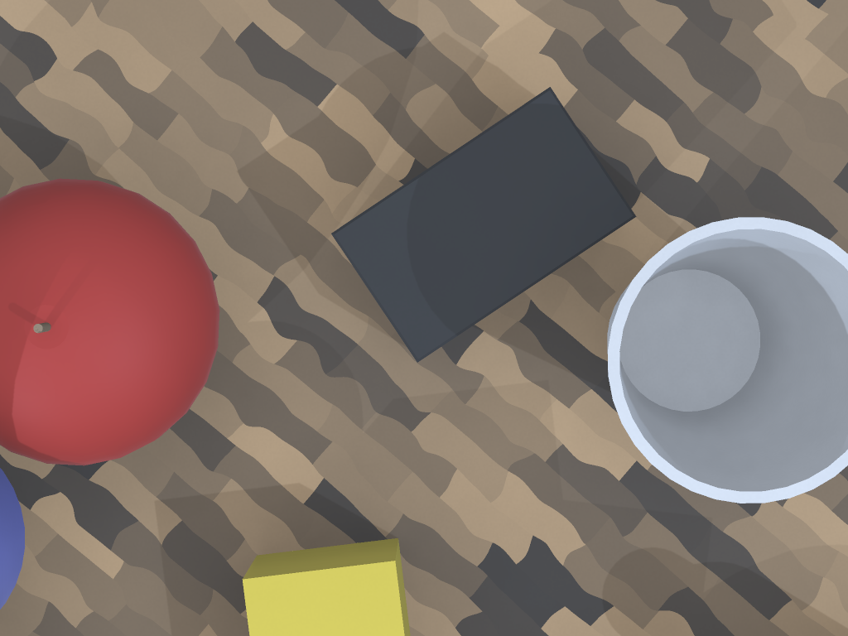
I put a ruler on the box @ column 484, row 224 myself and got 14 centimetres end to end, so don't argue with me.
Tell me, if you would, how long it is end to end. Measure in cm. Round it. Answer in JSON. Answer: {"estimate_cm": 14}
